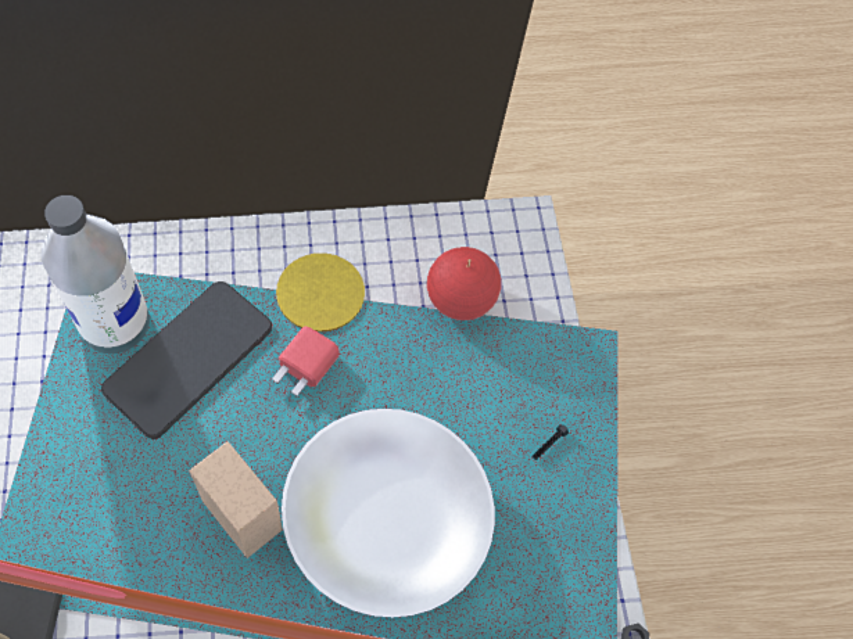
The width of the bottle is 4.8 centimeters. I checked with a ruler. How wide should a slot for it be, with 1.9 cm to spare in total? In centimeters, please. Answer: 6.7 cm
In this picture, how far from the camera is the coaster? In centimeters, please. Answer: Roughly 67.5 cm
